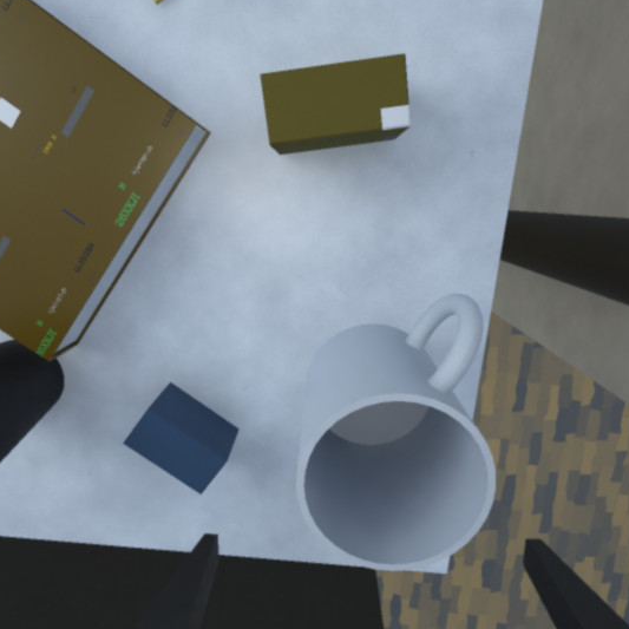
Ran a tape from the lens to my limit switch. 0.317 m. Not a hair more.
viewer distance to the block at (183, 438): 0.258 m
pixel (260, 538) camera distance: 0.316 m
